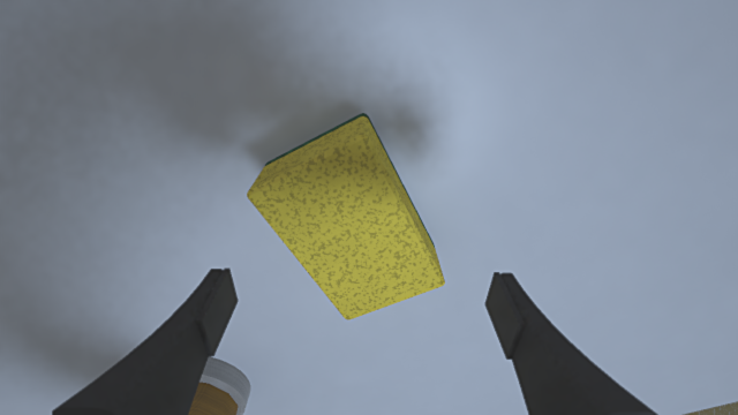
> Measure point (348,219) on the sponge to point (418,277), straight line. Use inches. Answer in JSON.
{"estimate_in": 2.3}
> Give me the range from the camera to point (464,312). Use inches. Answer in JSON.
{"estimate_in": 10.7}
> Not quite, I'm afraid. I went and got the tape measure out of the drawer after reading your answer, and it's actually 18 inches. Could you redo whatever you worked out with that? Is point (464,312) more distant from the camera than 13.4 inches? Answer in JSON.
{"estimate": true}
